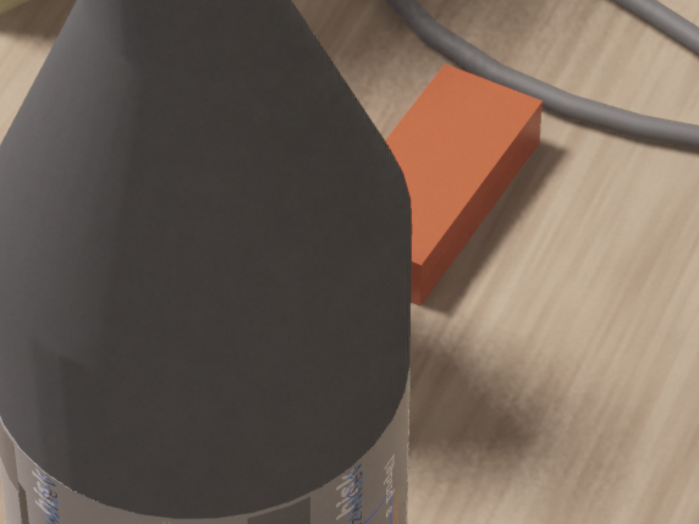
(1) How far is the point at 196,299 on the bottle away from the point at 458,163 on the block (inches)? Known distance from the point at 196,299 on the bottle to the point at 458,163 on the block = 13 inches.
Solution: 13 inches
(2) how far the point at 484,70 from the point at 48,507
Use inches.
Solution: about 14 inches
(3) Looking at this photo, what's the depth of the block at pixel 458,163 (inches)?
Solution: about 38 inches
